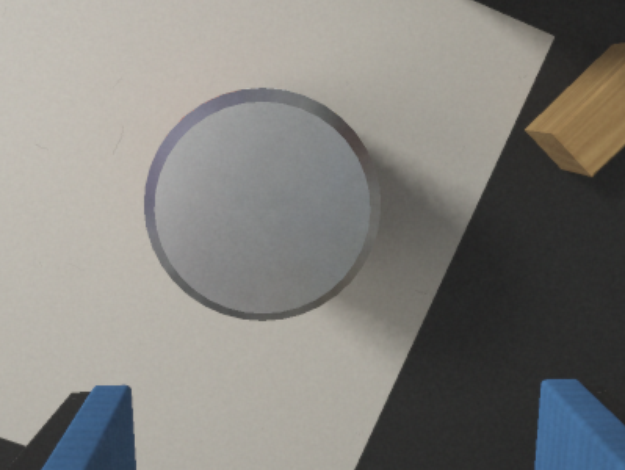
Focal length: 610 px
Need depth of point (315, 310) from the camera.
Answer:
around 31.2 centimetres
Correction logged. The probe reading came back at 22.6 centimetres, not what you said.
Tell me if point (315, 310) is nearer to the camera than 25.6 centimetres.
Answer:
yep
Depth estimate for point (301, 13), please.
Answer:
around 20.2 centimetres
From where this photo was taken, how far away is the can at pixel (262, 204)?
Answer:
around 13.5 centimetres
